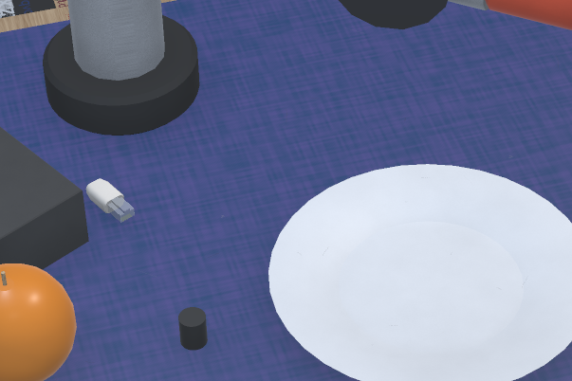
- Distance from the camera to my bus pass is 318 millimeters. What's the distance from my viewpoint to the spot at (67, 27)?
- approximately 1437 millimeters
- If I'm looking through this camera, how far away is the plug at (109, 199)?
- approximately 1333 millimeters
